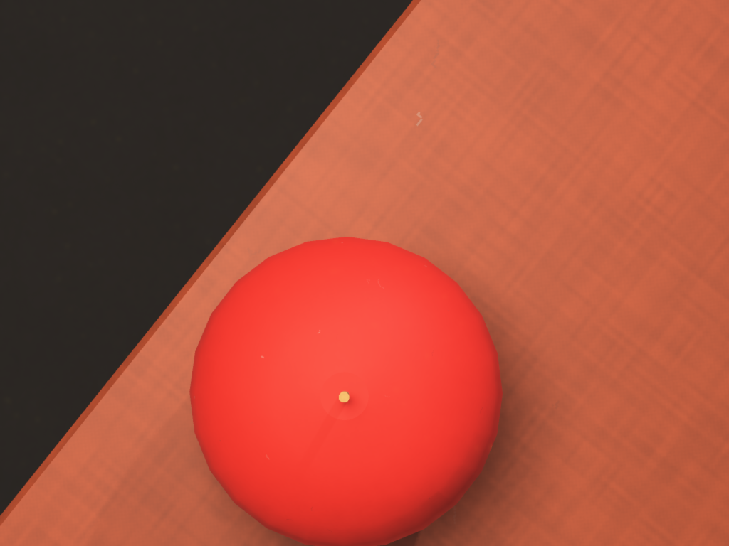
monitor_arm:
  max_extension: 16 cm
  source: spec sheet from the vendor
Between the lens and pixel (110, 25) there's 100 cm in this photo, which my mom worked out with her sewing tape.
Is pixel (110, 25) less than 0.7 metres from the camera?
nope
